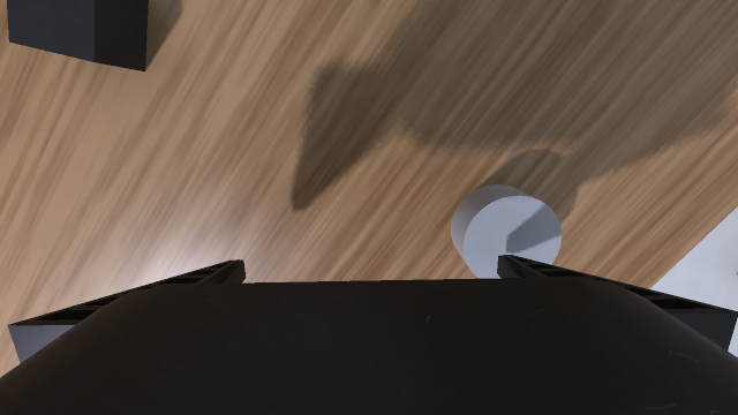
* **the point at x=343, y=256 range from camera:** 16 cm
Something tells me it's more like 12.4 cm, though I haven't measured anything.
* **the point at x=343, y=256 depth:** 16 cm
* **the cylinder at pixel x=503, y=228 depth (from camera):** 13.4 cm
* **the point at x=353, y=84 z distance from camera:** 13.8 cm
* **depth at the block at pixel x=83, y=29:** 10.7 cm
